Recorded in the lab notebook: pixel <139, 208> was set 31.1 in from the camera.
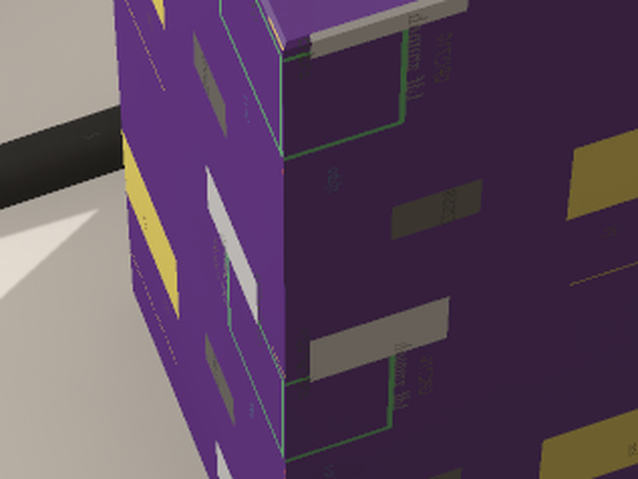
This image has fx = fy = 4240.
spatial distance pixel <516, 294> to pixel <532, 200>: 1.2 in
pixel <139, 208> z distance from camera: 31.1 in
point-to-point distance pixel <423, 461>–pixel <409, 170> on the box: 3.9 in
